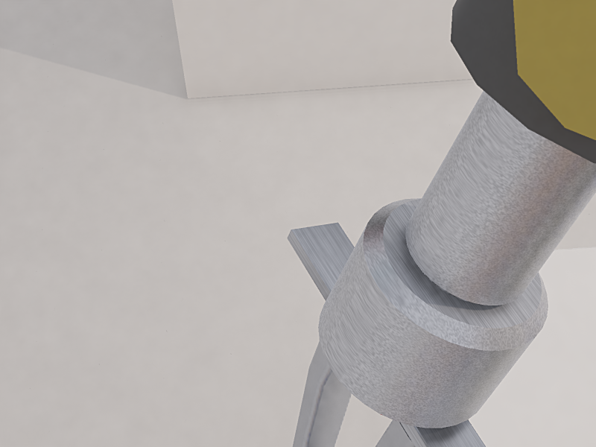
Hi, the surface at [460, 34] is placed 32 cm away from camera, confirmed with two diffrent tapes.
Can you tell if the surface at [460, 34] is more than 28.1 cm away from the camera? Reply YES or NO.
YES
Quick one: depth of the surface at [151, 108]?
234.1 cm
